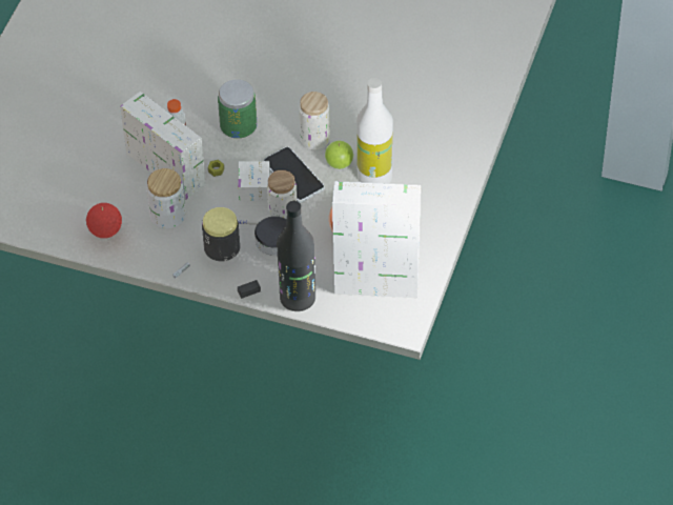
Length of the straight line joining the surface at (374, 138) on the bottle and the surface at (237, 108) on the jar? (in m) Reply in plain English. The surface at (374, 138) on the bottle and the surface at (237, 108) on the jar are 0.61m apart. You said it's 0.61m.
